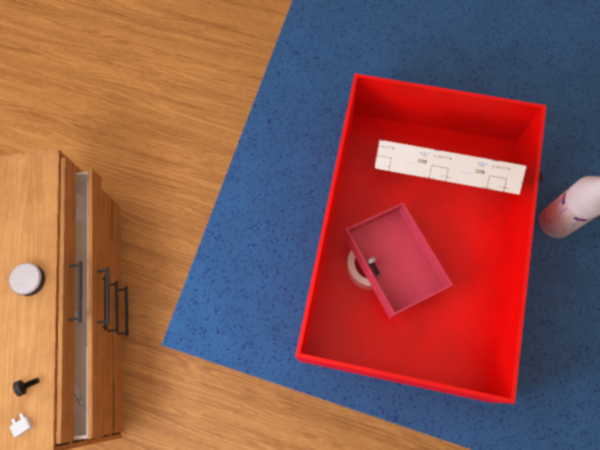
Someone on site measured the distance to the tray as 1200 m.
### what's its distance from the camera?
Roughly 1226 millimeters. The 1200 m figure must have the wrong number or unit.

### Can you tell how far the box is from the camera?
approx. 1119 millimeters

